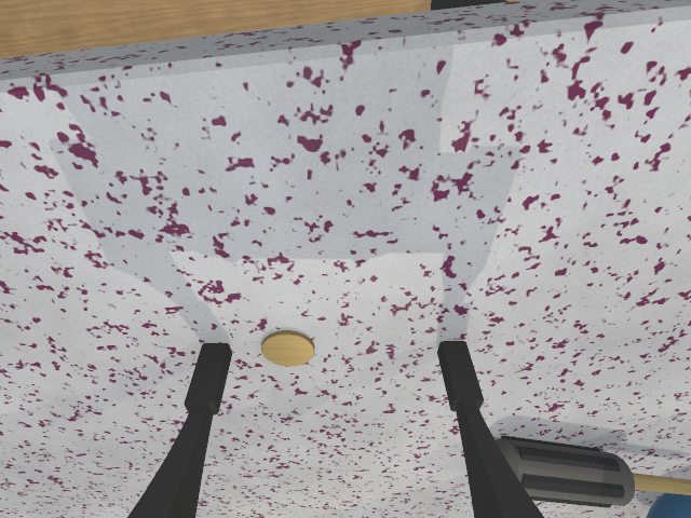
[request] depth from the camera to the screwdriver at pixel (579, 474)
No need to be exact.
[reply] about 17 centimetres
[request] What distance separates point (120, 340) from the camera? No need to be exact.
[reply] about 14 centimetres
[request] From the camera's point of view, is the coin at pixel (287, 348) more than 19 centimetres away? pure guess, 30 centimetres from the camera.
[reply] no
